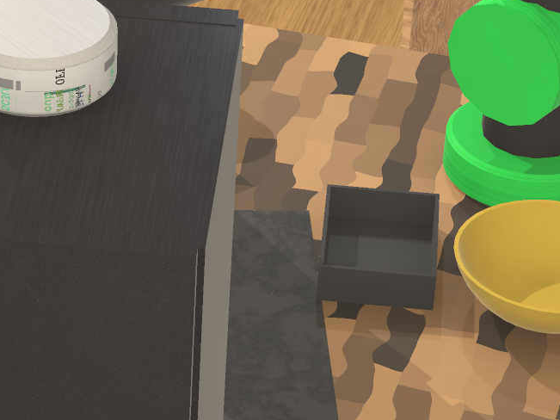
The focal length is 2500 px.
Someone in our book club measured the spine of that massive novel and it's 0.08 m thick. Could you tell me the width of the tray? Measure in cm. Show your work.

Distance ≈ 176.3 cm
Opposite edges: (321, 241), (436, 252)
Apparent span = √((436 - 321)² + (252 - 241)²) = 116 px
Real span = distance × apparent span / focal length = 176.3 × 116 / 2500 = 8.2 cm
